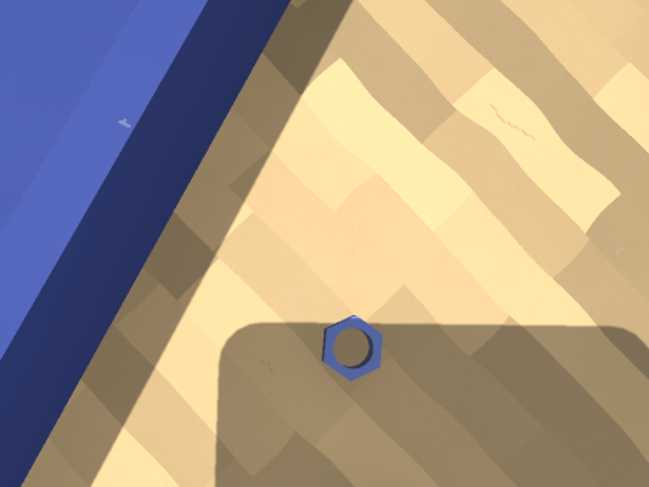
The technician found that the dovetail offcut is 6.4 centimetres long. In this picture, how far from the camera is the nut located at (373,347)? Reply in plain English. I'd say 10.9 centimetres.
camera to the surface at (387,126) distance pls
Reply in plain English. The surface at (387,126) sits about 11.9 centimetres away.
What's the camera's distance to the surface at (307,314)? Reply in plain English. Around 11.4 centimetres.
